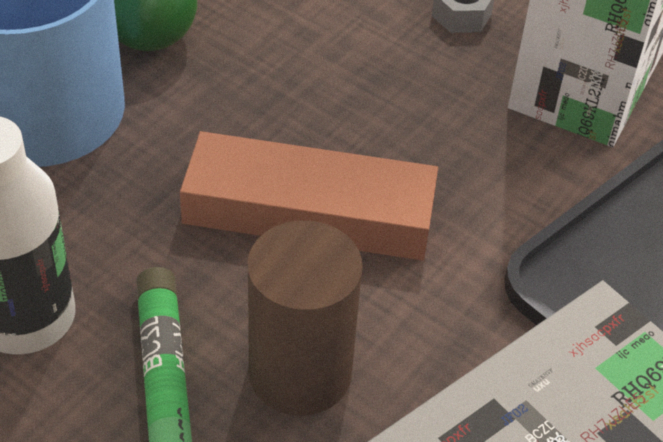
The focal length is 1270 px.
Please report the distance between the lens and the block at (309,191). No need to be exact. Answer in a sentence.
The depth is 0.63m.
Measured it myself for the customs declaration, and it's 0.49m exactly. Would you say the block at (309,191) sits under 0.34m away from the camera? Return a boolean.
False
